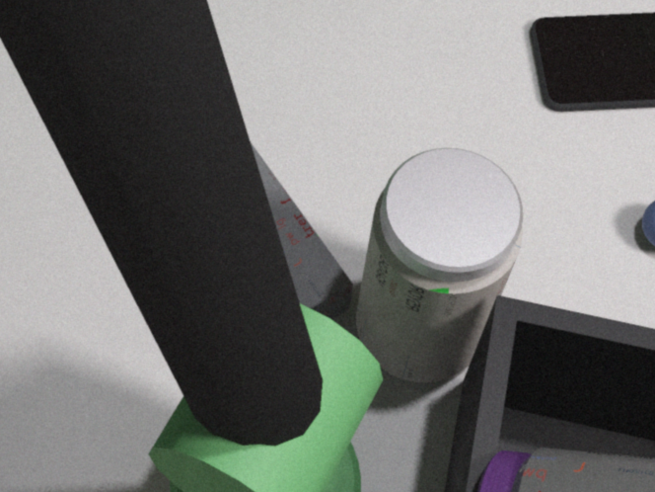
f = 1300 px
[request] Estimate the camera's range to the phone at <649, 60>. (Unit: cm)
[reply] 85.1
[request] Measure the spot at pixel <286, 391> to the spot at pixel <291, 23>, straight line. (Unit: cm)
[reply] 39.3
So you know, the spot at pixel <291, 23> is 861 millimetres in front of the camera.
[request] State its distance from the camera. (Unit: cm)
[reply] 86.1
